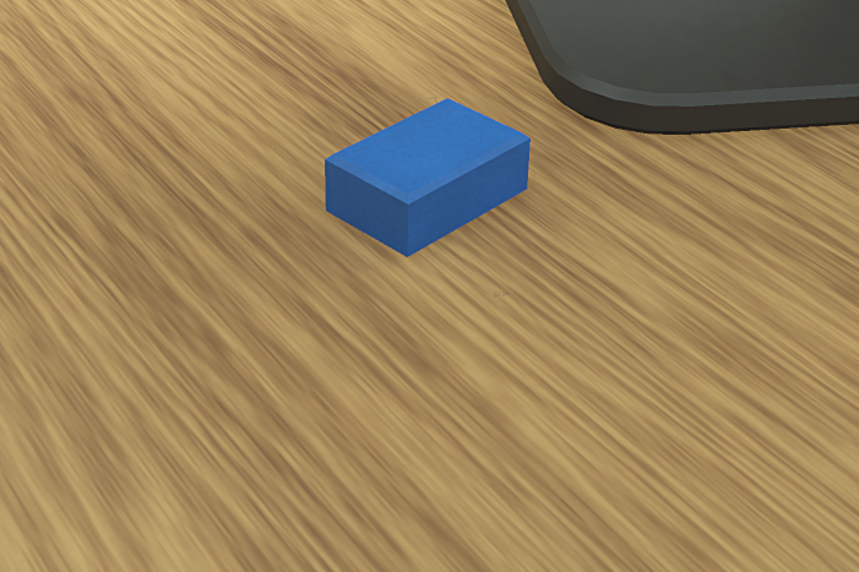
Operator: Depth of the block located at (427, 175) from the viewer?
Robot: Roughly 0.276 m from the viewpoint.
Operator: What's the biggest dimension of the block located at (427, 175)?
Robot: Somewhere around 0.038 m.
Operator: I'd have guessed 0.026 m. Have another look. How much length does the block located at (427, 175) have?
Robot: Looks like 0.038 m.
